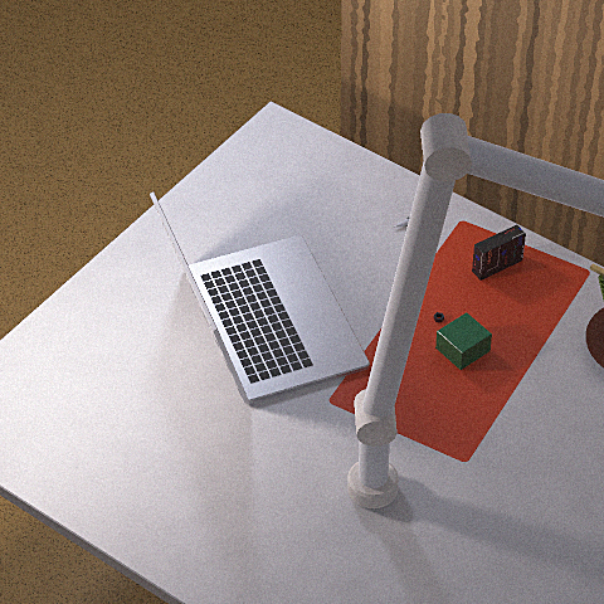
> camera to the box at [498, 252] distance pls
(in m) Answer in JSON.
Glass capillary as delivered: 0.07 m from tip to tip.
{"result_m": 3.26}
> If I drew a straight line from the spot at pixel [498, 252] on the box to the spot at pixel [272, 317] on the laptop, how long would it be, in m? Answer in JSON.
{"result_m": 0.41}
